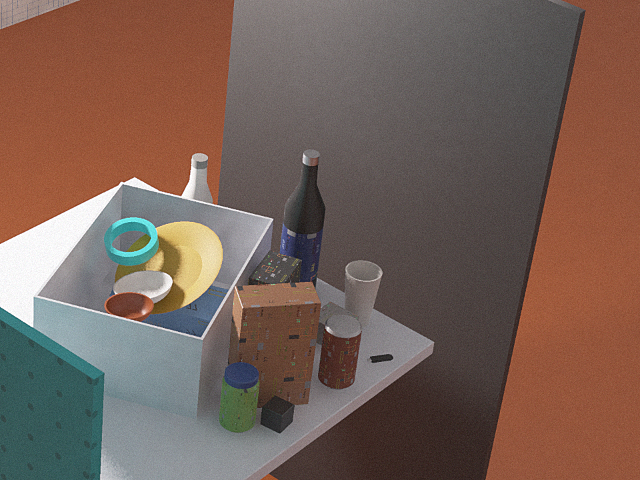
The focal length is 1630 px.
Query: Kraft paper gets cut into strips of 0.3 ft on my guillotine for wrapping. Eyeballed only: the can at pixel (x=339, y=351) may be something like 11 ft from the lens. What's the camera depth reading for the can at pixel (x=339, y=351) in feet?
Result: 9.3 ft
